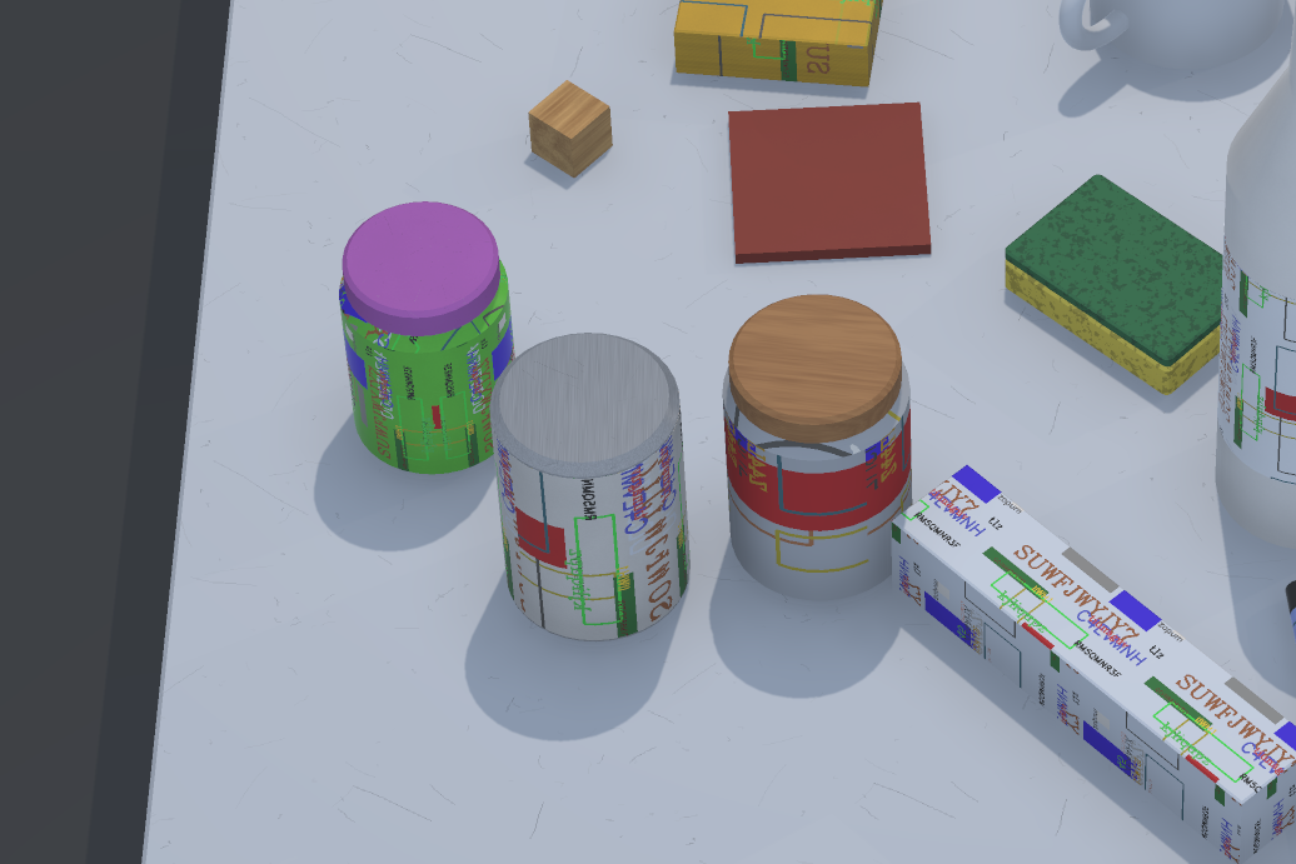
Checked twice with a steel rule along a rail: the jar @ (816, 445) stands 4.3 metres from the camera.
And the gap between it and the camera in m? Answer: 4.3 metres
